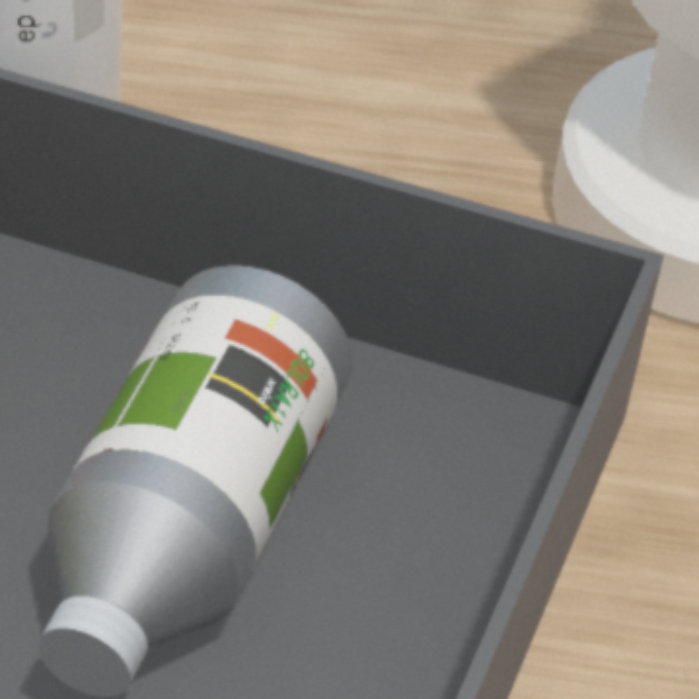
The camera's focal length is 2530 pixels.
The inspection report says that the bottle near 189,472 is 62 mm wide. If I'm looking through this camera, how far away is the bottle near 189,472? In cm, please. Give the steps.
Physical span ≈ 6.2 cm (given)
Endpoints: (93, 437), (272, 531)
Apparent span = sqrt((272 - 93)^2 + (531 - 437)^2) = 202 px
Depth = focal length * physical span / apparent span = 2530 * 6.2 / 202 = 77.7 cm
